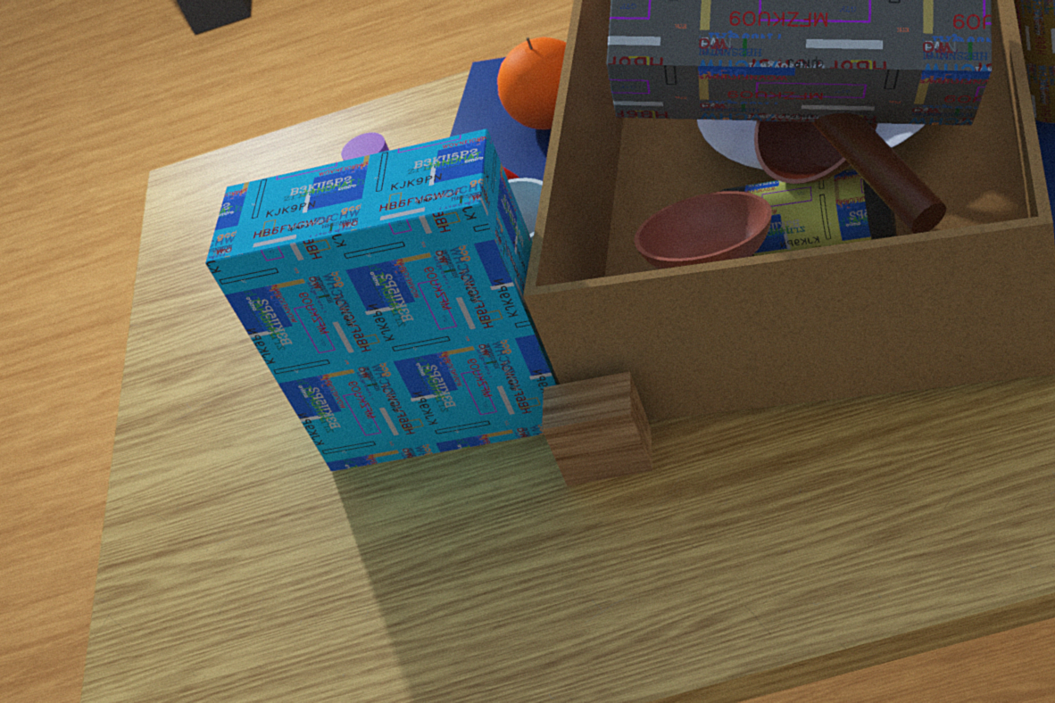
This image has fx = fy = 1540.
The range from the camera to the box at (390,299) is 91.3cm.
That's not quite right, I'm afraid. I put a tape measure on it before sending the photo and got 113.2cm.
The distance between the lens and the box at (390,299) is 113.2cm.
